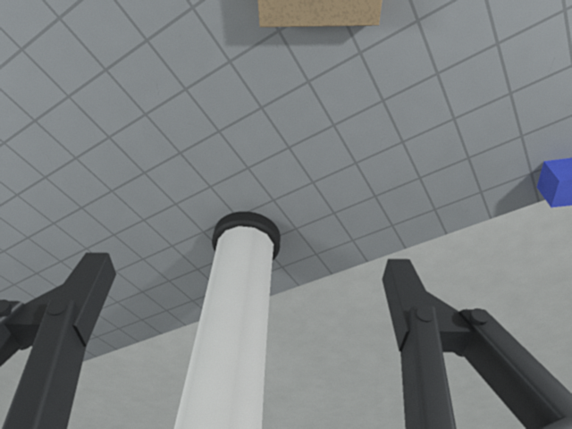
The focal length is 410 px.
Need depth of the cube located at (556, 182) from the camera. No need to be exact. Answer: 43 cm
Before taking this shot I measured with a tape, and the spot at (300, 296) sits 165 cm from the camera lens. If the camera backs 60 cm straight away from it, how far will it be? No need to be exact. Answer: 225 cm
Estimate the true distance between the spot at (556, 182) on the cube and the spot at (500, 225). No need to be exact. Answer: 102 cm
